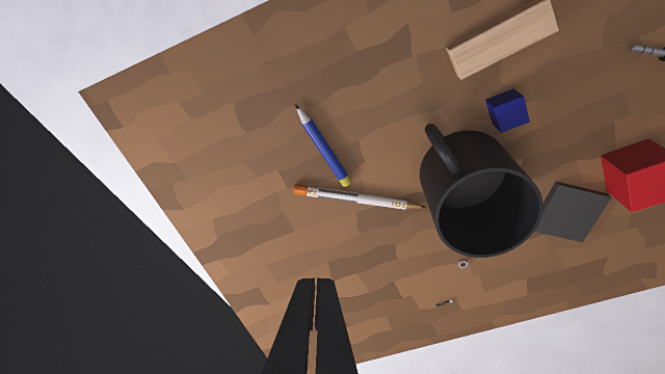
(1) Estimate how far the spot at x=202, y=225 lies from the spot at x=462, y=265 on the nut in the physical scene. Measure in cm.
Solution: 29.9
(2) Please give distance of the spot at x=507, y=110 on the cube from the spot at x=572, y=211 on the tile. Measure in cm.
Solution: 14.7
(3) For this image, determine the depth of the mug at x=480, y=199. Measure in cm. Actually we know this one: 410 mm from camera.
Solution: 41
